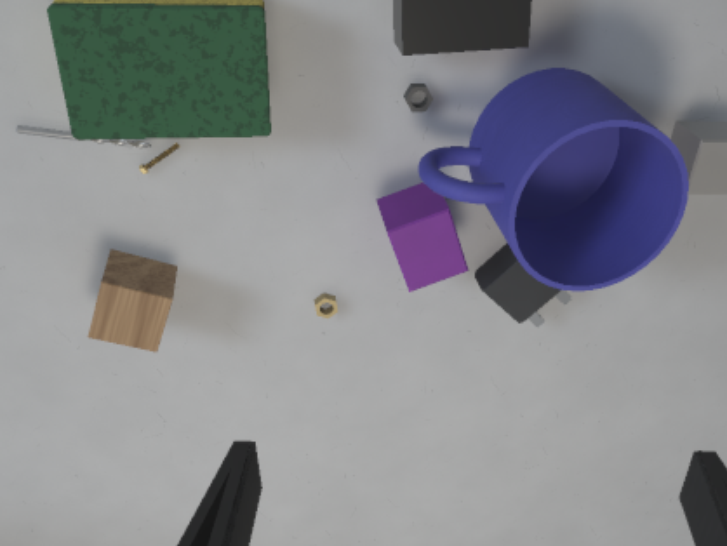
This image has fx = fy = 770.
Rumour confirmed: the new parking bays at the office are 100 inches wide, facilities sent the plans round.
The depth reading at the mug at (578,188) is 18 inches.
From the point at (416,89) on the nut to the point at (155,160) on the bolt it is 5 inches.
